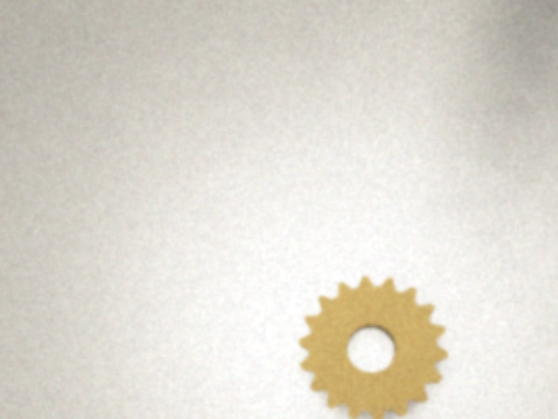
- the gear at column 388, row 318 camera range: 0.221 meters
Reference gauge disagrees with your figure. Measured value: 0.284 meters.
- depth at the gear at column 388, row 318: 0.284 meters
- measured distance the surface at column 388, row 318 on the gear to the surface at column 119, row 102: 0.149 meters
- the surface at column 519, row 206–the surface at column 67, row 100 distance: 0.194 meters
